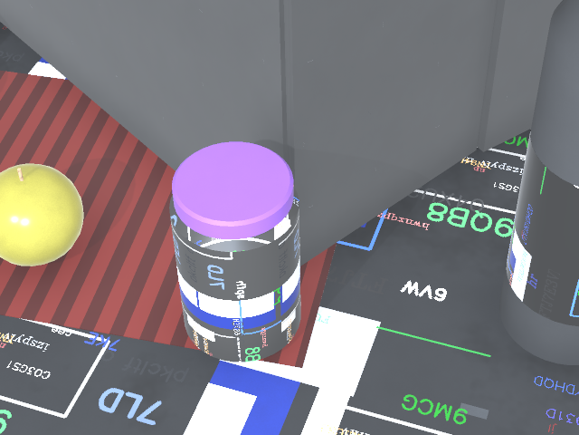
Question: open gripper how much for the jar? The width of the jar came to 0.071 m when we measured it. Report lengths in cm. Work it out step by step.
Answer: Real size ≈ 7.1 cm (your figure)
So the width is 7.1 cm.
